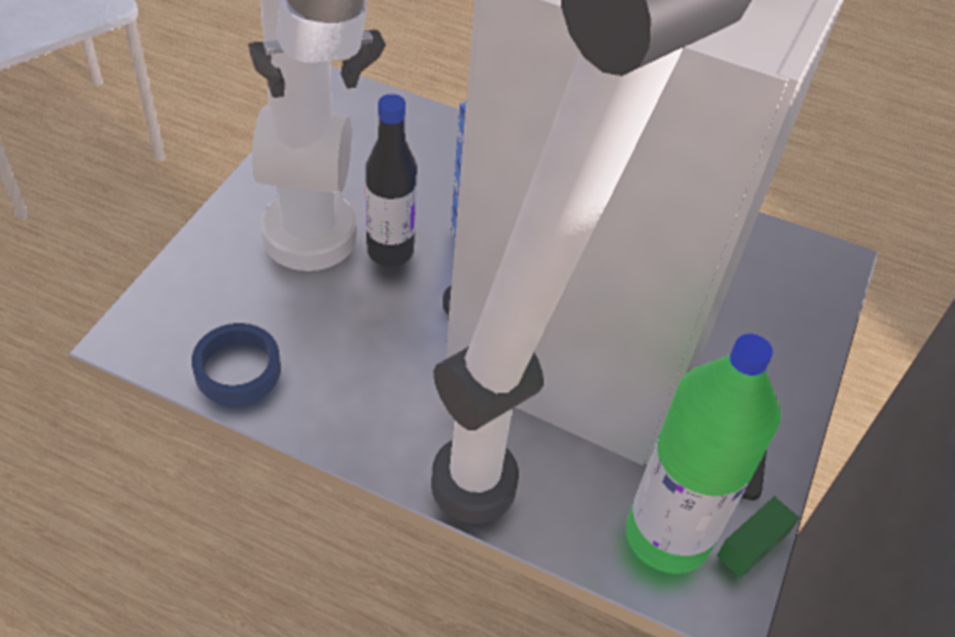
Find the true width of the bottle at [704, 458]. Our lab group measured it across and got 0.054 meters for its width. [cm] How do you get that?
Real span = 5.4 cm (from the question)
There's nothing to calculate: the width is 5.4 cm.
